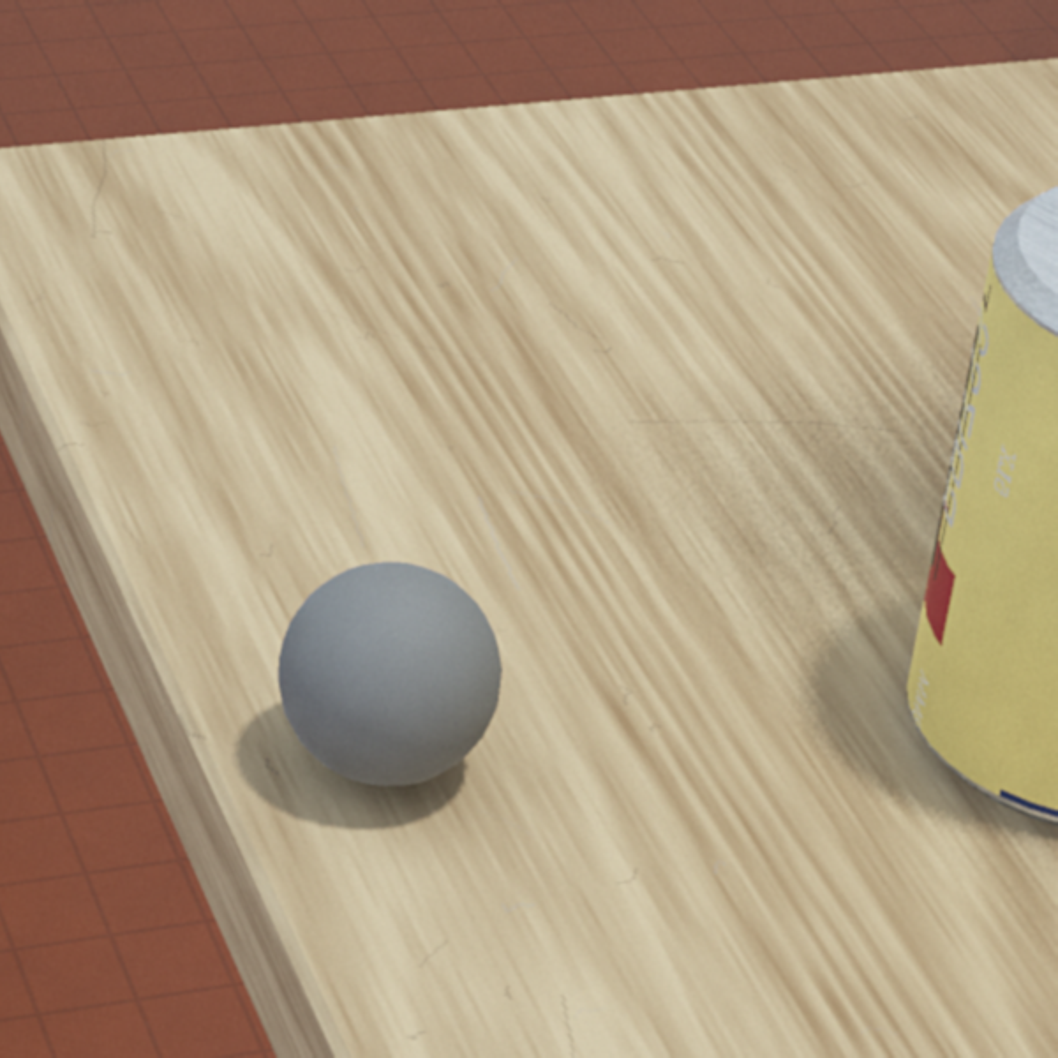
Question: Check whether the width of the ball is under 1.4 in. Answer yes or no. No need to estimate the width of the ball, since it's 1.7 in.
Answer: No.

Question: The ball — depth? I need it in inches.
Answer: That's 29.1 in.

